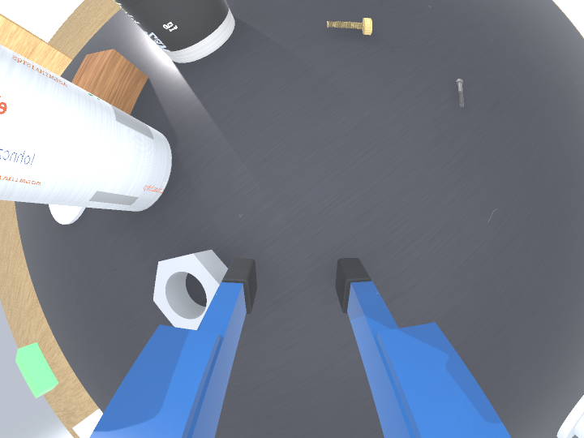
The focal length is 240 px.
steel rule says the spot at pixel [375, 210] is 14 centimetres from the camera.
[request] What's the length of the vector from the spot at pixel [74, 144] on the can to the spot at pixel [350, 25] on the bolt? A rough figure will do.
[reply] About 19 centimetres.
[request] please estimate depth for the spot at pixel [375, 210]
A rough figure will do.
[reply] 14 centimetres.
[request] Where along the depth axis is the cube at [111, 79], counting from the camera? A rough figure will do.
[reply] About 13 centimetres.
